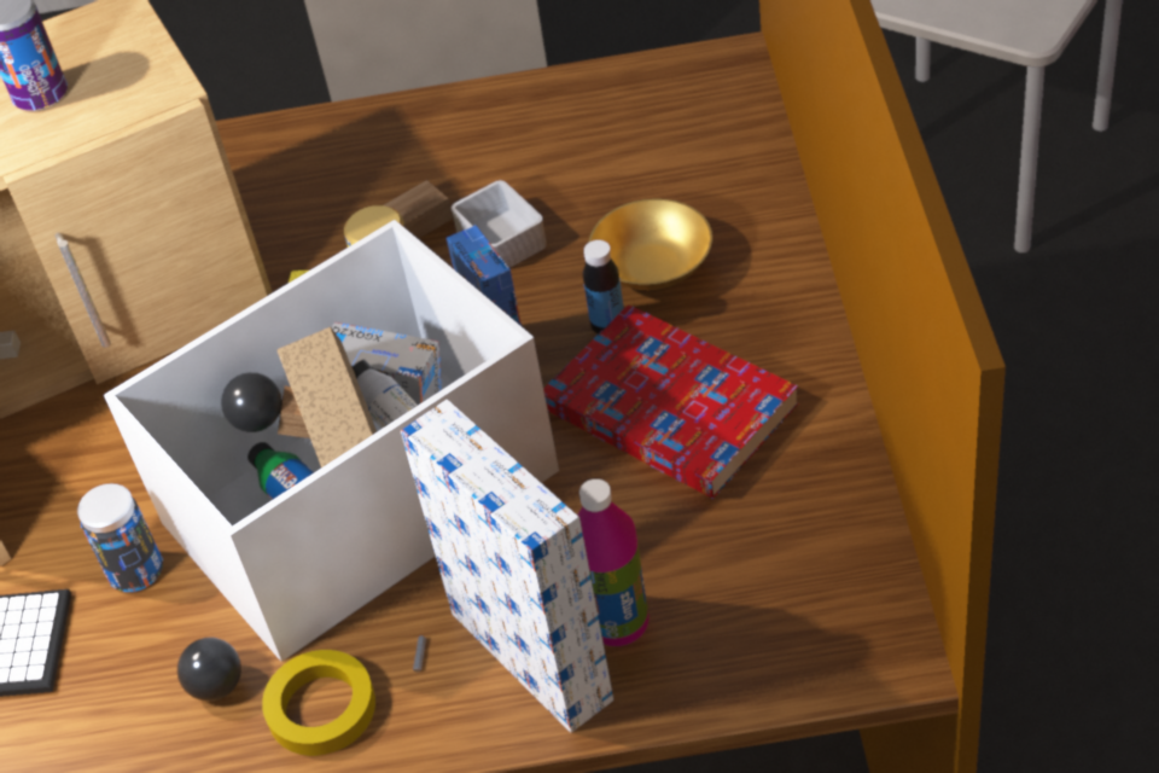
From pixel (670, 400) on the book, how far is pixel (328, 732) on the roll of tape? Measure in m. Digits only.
0.5
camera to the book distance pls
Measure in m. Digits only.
2.2
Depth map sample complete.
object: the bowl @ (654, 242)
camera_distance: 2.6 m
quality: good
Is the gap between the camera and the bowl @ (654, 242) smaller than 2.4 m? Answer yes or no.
No.
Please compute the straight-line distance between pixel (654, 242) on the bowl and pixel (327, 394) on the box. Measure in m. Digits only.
0.6
